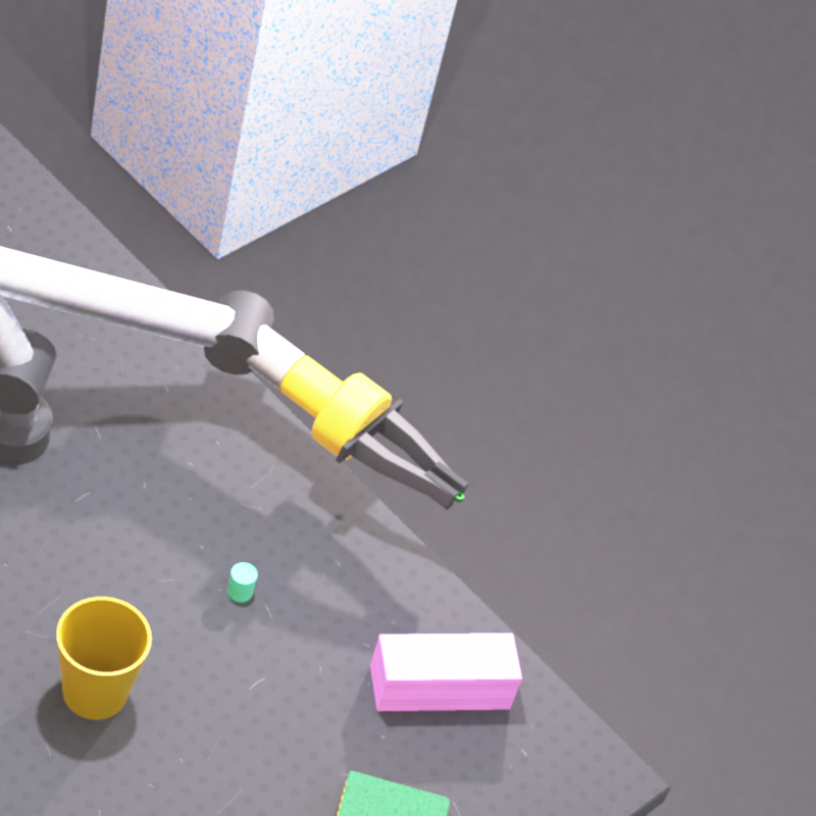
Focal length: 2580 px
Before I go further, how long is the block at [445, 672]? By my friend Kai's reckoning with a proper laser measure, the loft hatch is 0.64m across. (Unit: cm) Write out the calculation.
Distance from the camera ≈ 247.9 cm
Endpoints: (371, 672), (519, 671)
Apparent size = √((519 - 371)² + (672 - 671)²) = 148 px
Actual size = distance from the camera × apparent size / focal length = 247.9 × 148 / 2580 = 14.2 cm
